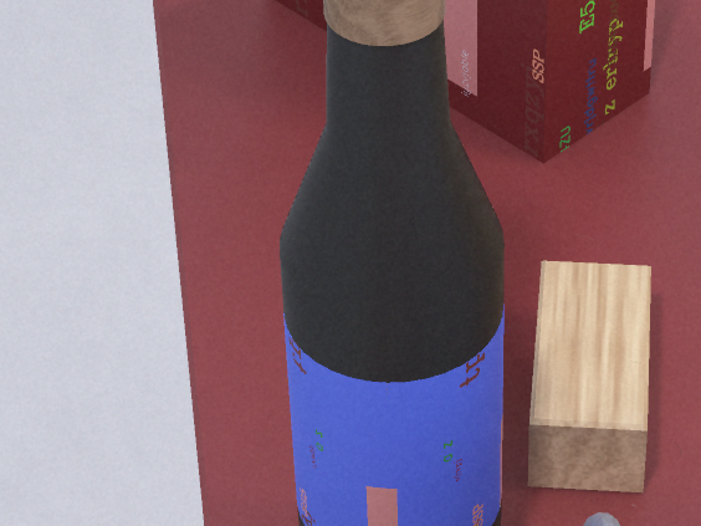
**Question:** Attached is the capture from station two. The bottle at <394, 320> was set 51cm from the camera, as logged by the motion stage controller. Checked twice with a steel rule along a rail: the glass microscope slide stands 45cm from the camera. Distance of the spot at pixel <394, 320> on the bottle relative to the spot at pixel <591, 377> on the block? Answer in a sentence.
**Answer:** Between the spot at pixel <591, 377> on the block and the spot at pixel <394, 320> on the bottle, the distance is 12.6cm.

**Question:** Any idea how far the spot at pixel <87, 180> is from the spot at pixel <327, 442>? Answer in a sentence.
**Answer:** Measured in 3D, the distance from the spot at pixel <87, 180> to the spot at pixel <327, 442> is 124.1cm.

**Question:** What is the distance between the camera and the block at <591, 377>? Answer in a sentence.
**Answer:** Measured from the camera, the block at <591, 377> is 62.2cm away.

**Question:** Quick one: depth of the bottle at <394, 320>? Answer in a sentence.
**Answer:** The bottle at <394, 320> is at a depth of 51cm.

